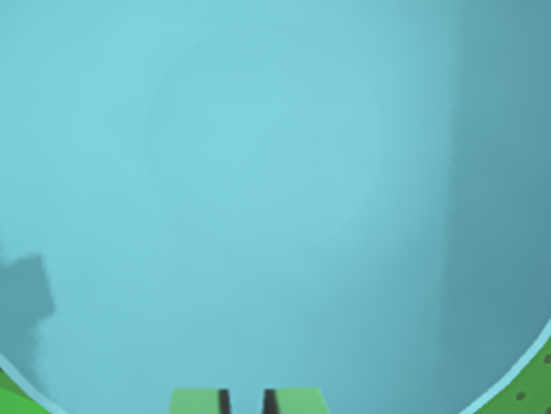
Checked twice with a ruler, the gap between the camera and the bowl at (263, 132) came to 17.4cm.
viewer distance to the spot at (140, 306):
17.5cm
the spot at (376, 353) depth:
17.7cm
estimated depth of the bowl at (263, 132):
17.4cm
